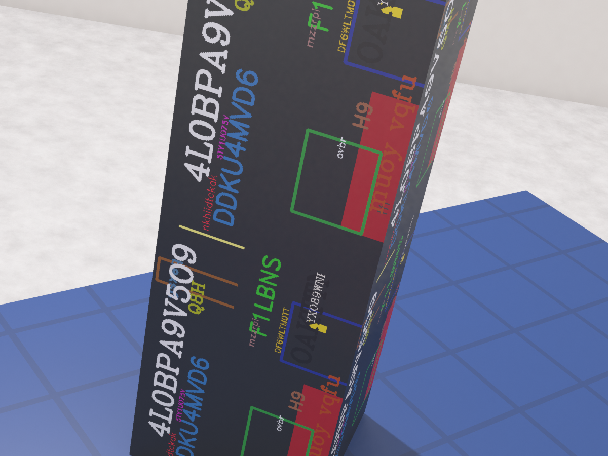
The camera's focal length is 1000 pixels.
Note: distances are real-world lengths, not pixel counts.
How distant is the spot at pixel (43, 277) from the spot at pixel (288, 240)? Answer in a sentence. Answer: I get 163 centimeters.
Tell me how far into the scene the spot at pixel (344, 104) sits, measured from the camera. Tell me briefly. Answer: Approximately 26.8 centimeters.
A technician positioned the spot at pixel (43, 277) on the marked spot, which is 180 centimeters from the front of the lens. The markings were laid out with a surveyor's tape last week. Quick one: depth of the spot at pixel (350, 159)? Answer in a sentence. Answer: The camera is 26.7 centimeters from the spot at pixel (350, 159).
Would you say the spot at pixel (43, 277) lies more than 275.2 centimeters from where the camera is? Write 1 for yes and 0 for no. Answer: 0
